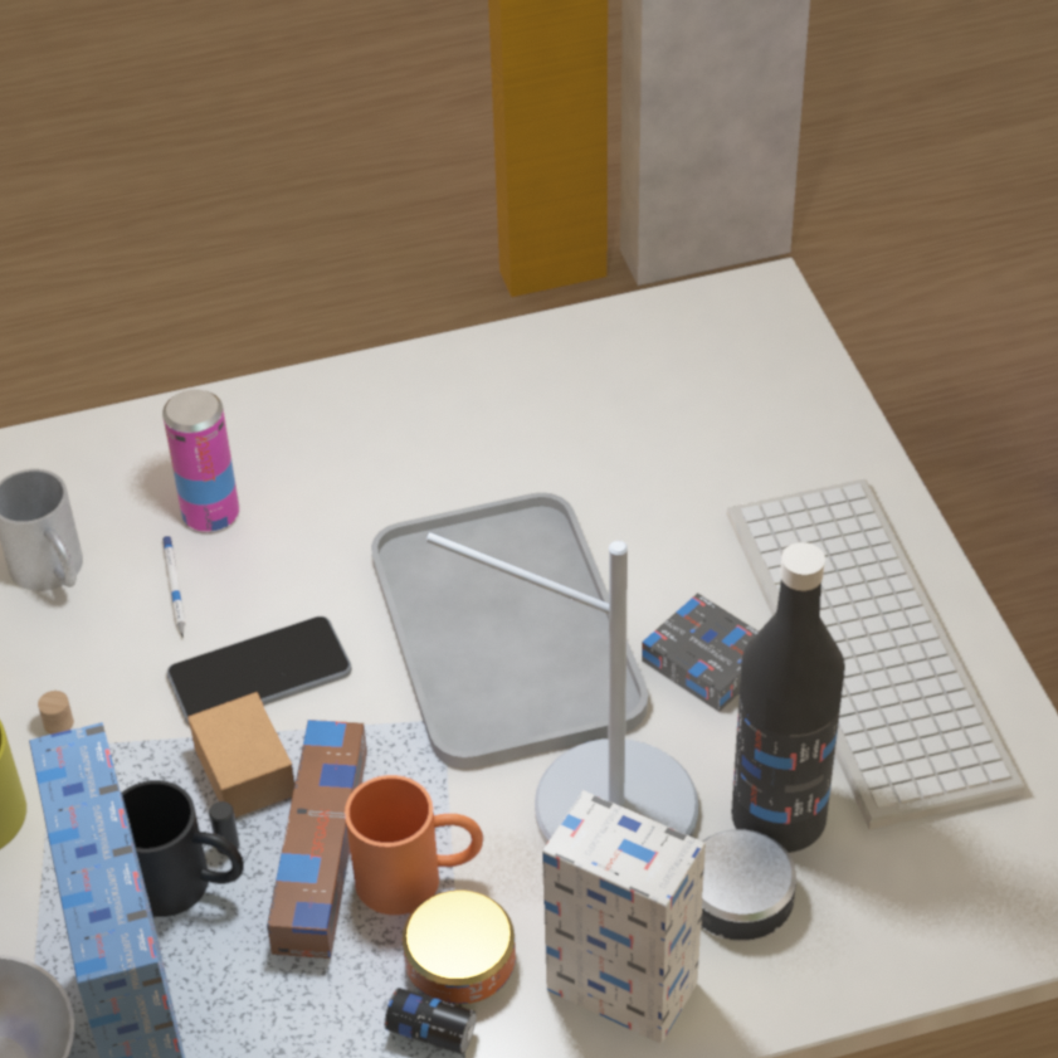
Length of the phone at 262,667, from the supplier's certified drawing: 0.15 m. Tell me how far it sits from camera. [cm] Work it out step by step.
Real span ≈ 15.0 cm (given)
Opposite edges: (176, 697), (341, 643)
Span in pixels = sqrt((341 - 176)^2 + (697 - 643)^2) = 174 px
Focal length ≈ 2310 px
Distance from the camera = focal length * real span / span in pixels = 2310 * 15.0 / 174 = 199.1 cm
